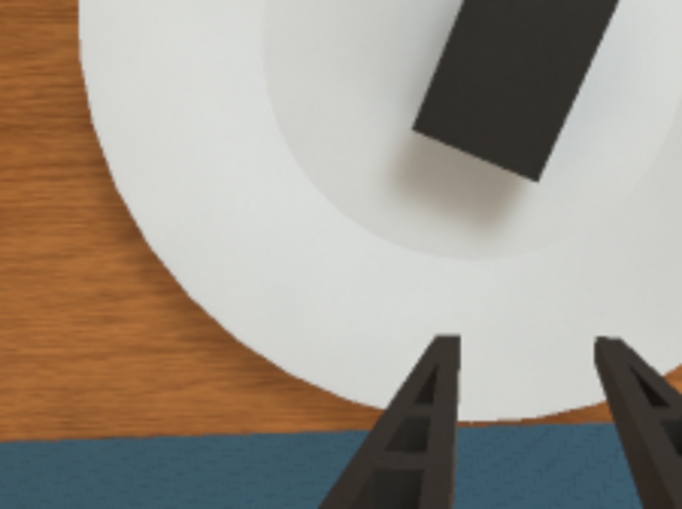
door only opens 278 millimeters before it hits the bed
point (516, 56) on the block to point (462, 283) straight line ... 91 millimeters
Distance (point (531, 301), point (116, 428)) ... 185 millimeters
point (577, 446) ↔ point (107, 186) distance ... 969 millimeters
